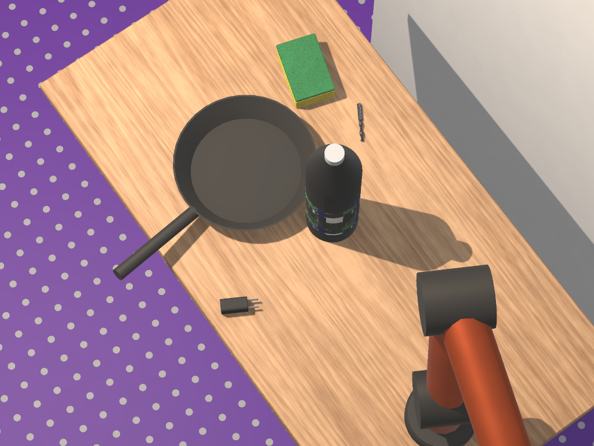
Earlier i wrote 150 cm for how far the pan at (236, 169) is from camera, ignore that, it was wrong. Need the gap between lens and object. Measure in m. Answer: 2.91
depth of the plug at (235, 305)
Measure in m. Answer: 2.82
